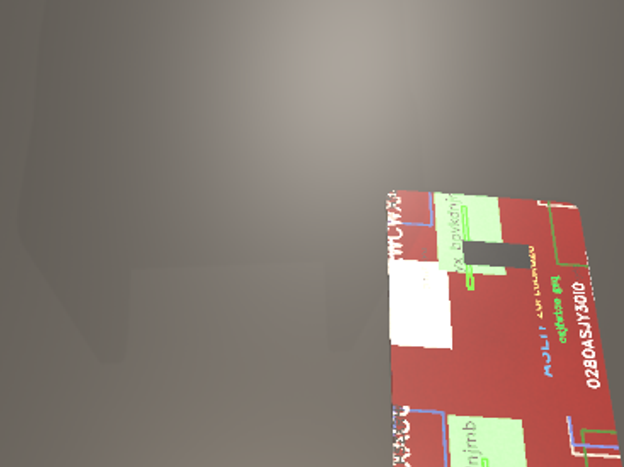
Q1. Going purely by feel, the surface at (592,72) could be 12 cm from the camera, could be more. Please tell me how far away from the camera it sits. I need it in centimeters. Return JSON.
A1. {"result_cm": 26}

